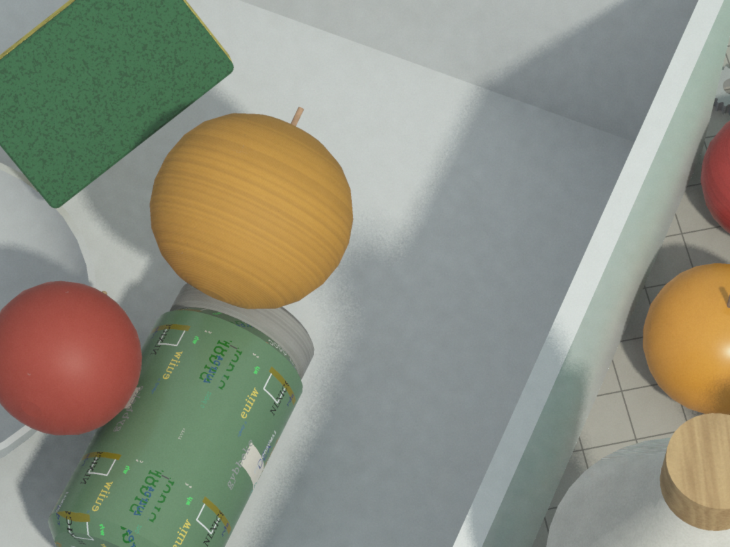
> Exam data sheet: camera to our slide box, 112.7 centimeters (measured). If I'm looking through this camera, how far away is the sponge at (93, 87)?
95.4 centimeters
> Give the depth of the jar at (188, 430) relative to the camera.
91.2 centimeters
